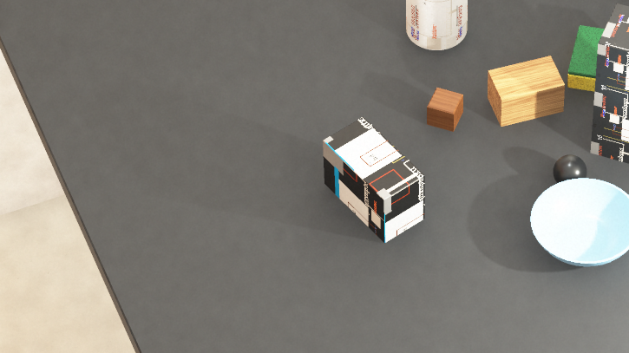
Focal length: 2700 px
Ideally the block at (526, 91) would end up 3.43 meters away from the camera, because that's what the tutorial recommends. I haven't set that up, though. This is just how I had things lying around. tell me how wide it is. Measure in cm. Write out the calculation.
Depth ≈ 346.5 cm
Edge pixels: (489, 100), (562, 82)
Size in pixels = √((562 − 489)² + (100 − 82)²) = 75 px
True size = depth × size in pixels ÷ focal length = 346.5 × 75 ÷ 2700 = 9.6 cm
